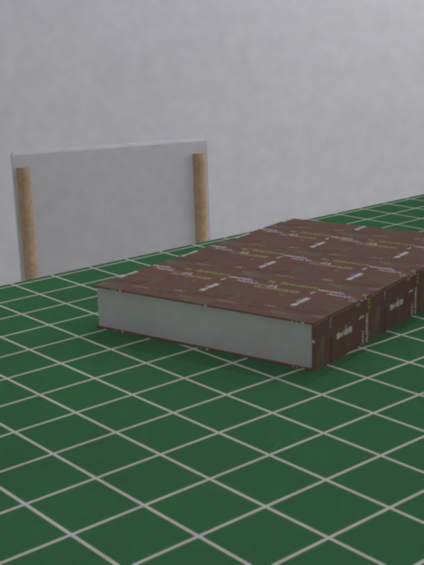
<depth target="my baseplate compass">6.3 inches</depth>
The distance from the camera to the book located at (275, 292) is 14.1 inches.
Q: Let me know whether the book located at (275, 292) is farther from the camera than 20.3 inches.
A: No
